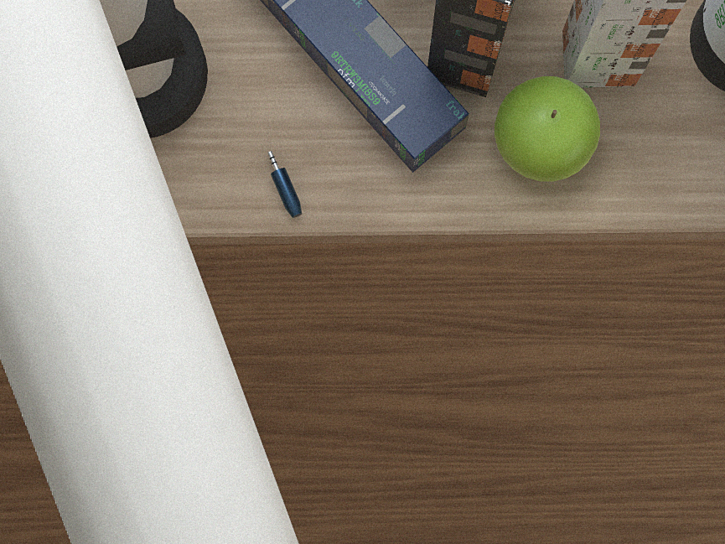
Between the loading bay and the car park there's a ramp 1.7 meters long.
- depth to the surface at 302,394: 1.83 meters
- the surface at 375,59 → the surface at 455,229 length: 0.12 meters
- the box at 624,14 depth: 0.83 meters
